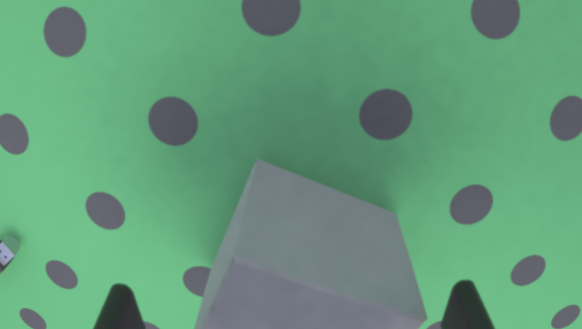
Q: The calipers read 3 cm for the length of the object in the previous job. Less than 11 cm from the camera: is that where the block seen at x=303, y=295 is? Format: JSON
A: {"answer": true}
